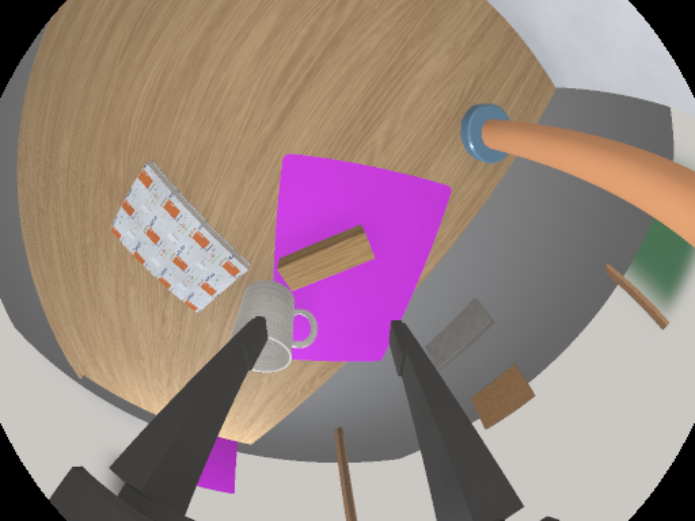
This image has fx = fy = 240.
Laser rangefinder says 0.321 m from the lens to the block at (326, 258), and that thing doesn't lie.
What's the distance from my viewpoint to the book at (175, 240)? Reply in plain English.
The z-distance from the camera to the book at (175, 240) is 0.286 m.
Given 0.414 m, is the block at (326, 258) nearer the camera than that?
Yes.
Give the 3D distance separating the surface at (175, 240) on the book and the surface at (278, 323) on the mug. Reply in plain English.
From the surface at (175, 240) on the book to the surface at (278, 323) on the mug it is 0.197 m.
